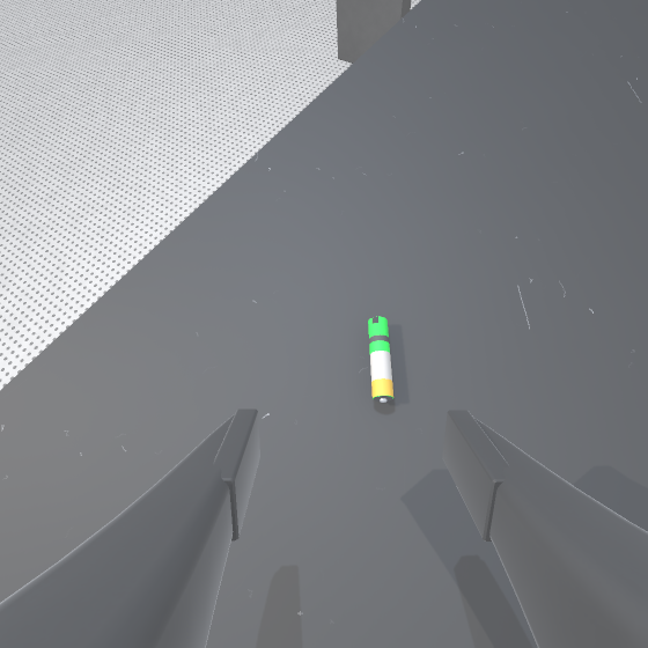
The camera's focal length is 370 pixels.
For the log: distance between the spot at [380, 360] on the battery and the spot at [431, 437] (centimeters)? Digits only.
4.4
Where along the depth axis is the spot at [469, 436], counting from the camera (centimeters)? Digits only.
10.5
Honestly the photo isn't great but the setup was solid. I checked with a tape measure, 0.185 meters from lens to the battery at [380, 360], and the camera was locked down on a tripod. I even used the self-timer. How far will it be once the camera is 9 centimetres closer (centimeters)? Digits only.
9.5
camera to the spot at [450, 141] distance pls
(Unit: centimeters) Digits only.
27.3
